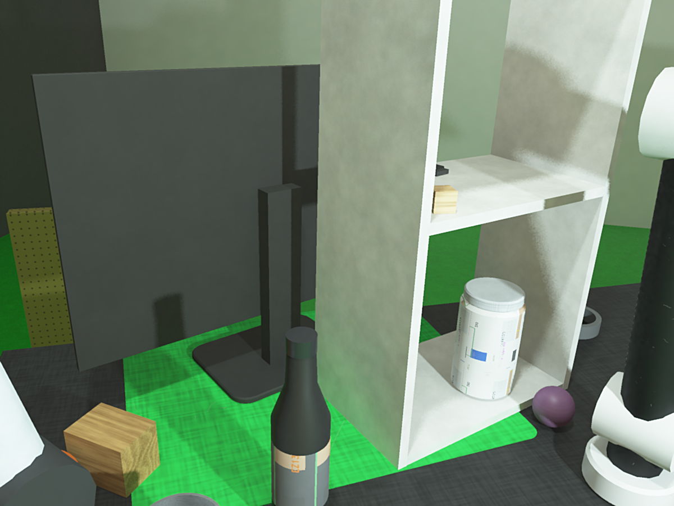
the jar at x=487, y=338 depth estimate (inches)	30.9
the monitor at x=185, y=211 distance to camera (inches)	29.7
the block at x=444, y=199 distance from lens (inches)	24.6
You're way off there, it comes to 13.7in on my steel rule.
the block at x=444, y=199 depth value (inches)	13.7
